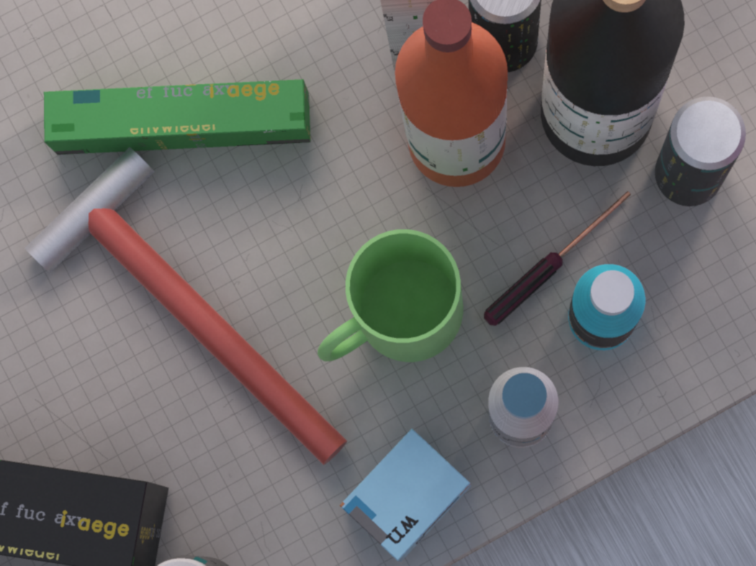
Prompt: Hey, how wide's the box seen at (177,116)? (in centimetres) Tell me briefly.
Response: About 5 centimetres.

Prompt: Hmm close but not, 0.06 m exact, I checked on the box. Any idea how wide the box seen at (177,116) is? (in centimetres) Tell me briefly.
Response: 6 centimetres

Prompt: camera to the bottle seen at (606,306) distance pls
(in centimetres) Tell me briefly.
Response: That's 156 centimetres.

